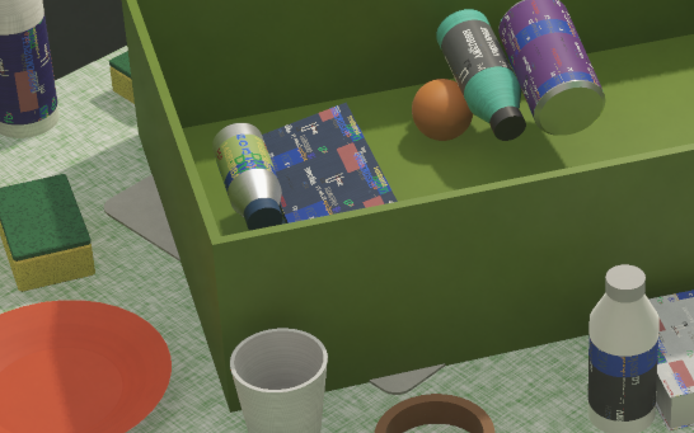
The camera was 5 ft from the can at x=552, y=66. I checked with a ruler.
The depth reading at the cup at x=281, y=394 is 4 ft.
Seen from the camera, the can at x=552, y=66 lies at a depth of 5 ft.
